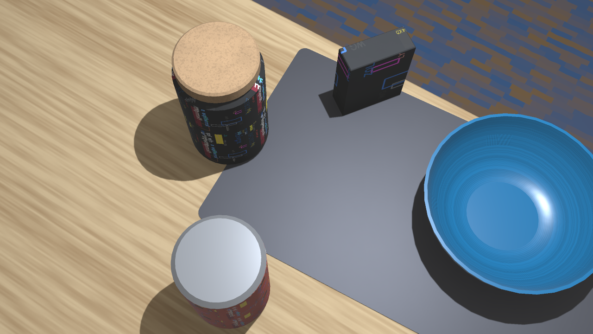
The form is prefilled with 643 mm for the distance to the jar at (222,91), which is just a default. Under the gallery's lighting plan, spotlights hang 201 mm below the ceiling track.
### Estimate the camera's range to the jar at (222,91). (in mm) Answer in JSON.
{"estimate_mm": 487}

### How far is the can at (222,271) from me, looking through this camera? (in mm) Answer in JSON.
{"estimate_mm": 461}

